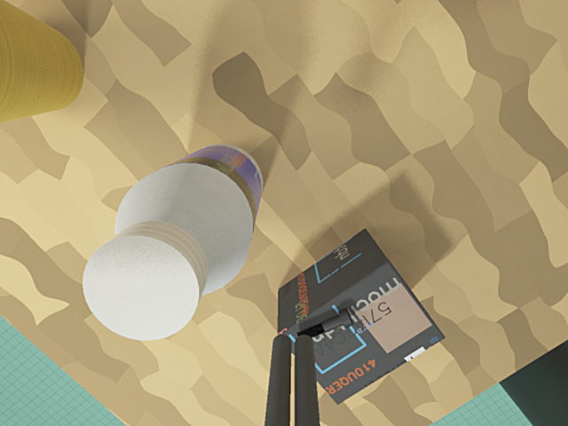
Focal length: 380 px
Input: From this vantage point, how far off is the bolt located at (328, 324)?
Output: 19.2 cm
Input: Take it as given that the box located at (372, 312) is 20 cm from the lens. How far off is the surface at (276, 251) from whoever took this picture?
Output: 25.1 cm
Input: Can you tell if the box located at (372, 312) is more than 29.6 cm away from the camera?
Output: no
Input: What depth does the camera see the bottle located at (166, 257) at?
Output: 9.7 cm
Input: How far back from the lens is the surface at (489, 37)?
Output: 21.8 cm
